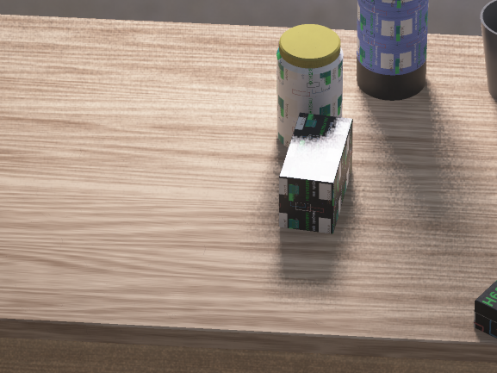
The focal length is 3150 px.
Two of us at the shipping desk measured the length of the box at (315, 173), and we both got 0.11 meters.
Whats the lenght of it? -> 0.11 meters.
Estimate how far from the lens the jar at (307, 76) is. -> 2.89 meters.
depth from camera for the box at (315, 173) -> 2.83 meters.
